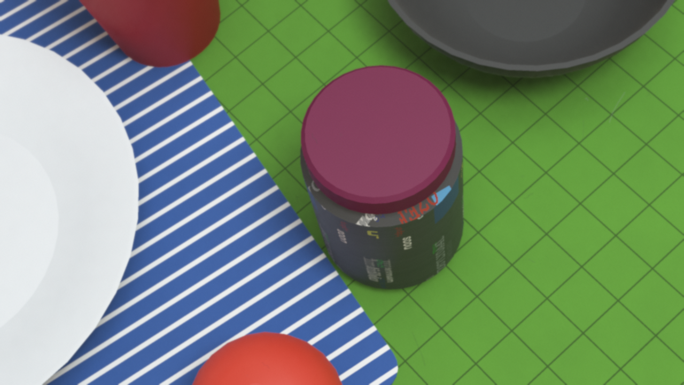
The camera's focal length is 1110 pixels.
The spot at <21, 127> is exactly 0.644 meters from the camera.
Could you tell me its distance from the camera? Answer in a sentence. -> The distance between the lens and the spot at <21, 127> is 0.644 meters.
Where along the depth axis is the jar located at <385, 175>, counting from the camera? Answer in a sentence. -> The range from the camera to the jar located at <385, 175> is 0.491 meters.
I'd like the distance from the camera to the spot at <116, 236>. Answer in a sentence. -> Along the camera's viewing axis, the spot at <116, 236> is 0.592 meters out.
